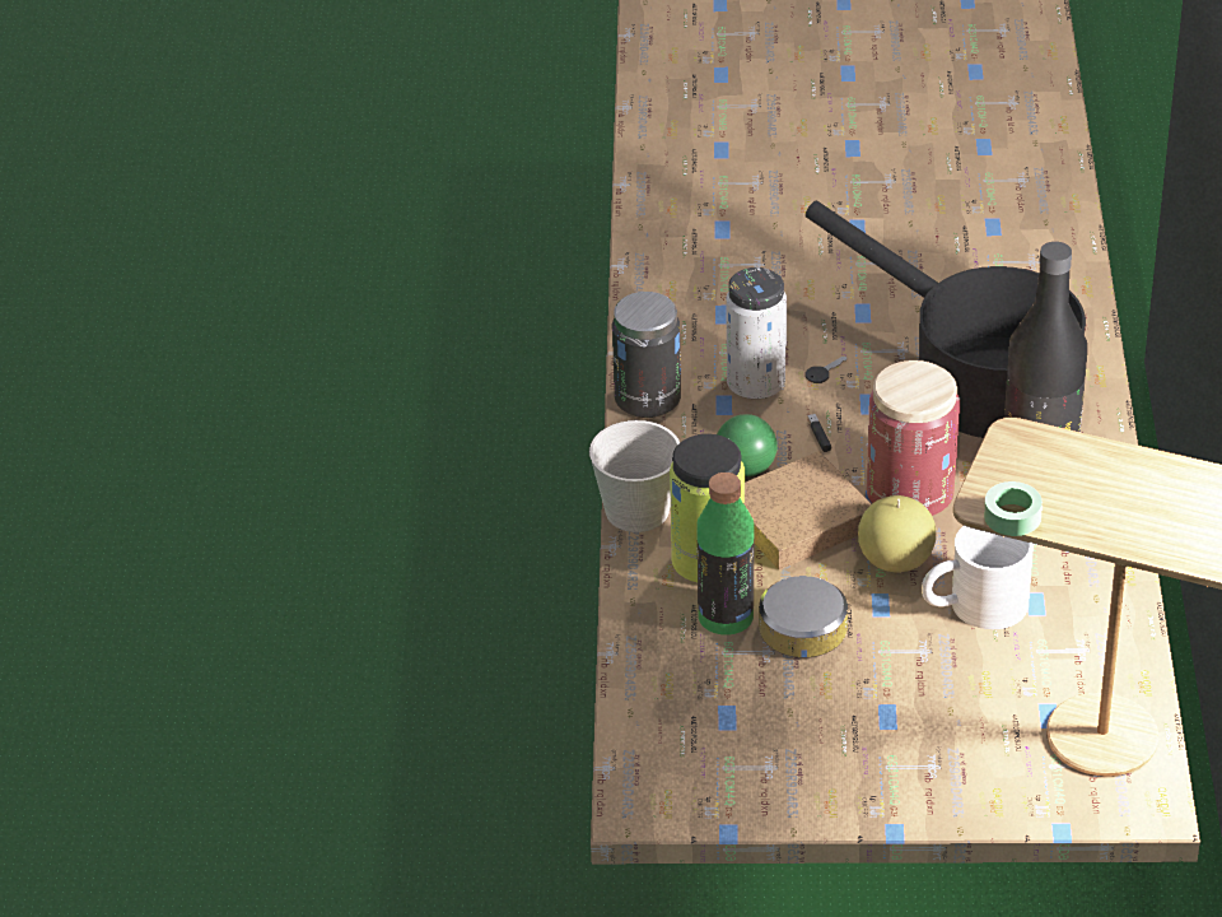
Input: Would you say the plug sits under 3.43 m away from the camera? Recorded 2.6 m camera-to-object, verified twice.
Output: Yes.
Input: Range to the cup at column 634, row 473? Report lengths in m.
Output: ~2.56 m.
